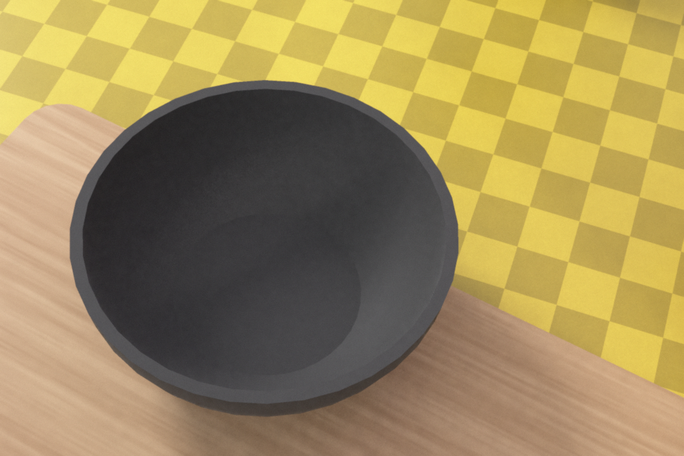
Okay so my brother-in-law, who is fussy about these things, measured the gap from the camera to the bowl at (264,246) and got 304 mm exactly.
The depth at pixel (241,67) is 345 mm.
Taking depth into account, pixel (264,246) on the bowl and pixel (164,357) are 44 mm apart.
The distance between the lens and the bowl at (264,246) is 304 mm.
